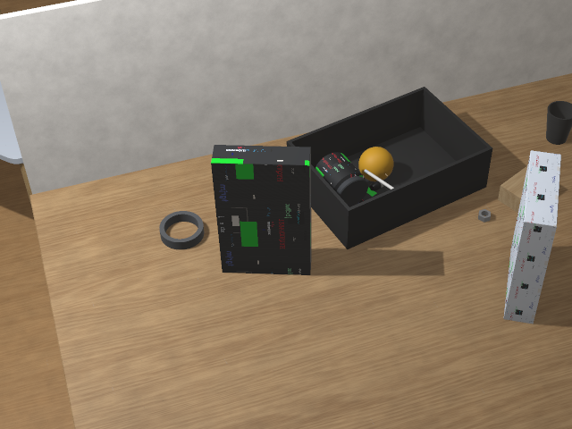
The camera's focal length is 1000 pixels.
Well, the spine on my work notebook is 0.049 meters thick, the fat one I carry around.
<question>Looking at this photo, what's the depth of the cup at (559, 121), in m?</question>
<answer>The depth is 2.3 meters.</answer>
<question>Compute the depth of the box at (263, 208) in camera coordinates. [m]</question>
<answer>It's about 2 meters away.</answer>
